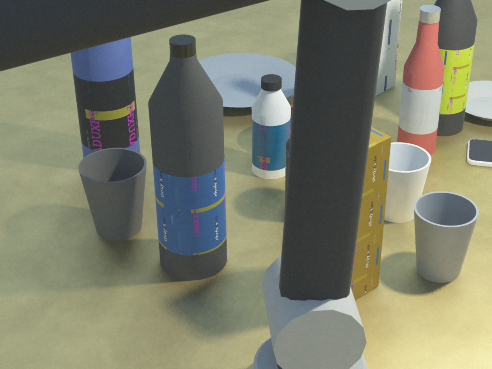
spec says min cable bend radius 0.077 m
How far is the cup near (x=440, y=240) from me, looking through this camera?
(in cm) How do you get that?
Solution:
True size ≈ 6.8 cm
Endpoints: (415, 237), (471, 237)
Size in pixels = 471 - 415 = 56 px
Focal length ≈ 910 px
Depth = focal length · true size / size in pixels = 910 · 6.8 / 56 = 110.5 cm
